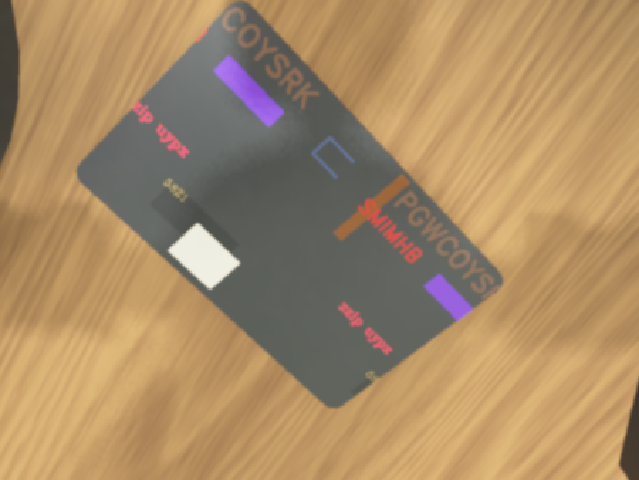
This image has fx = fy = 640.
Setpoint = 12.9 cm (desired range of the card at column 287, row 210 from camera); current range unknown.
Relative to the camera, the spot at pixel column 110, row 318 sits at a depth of 15.3 cm.
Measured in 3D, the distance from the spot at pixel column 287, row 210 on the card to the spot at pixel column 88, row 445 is 8.6 cm.
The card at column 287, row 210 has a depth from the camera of 14.1 cm.
